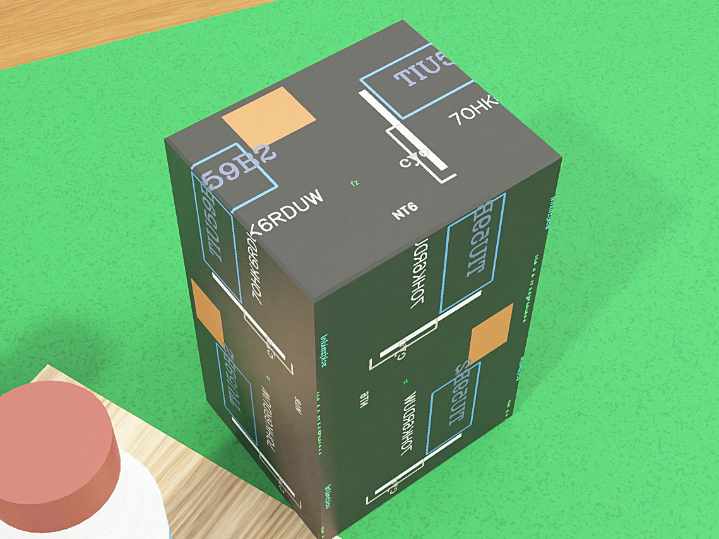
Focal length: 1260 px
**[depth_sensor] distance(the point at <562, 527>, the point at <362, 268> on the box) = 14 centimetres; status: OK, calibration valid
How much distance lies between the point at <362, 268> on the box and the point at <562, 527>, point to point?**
14 centimetres, going by the figure you gave.

